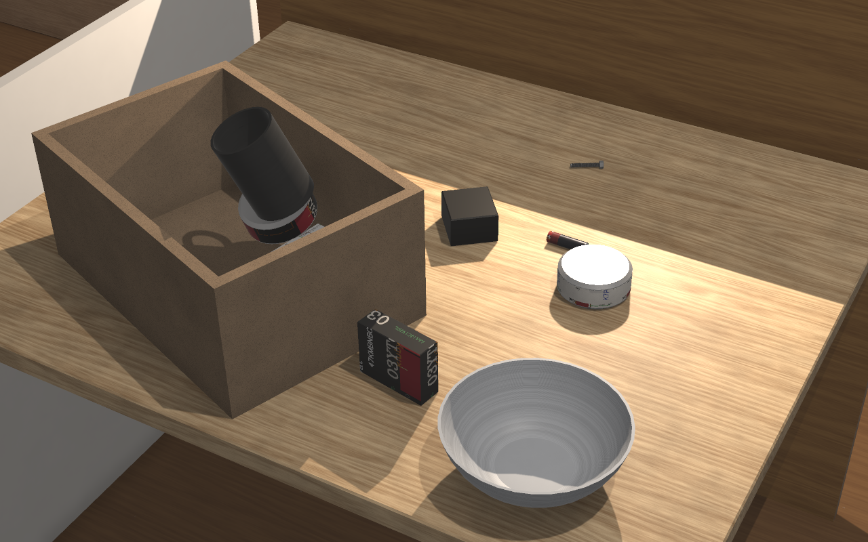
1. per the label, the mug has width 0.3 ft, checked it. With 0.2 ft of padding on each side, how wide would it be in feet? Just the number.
0.7
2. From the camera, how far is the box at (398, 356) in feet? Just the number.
5.8
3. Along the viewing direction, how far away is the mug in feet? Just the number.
6
